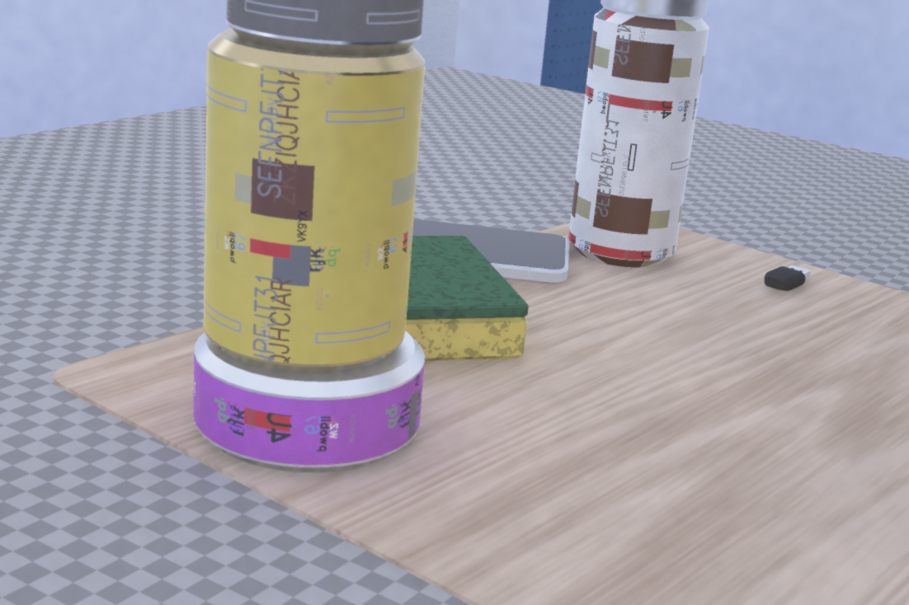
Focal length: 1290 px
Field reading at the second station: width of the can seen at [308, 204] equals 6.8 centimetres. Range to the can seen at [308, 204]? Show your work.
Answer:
Real span ≈ 6.8 cm (given)
Opposite edges: (205, 196), (413, 211)
Span in pixels = √((413 - 205)² + (211 - 196)²) = 209 px
Depth = focal length × real span / span in pixels = 1290 × 6.8 / 209 = 42.0 cm
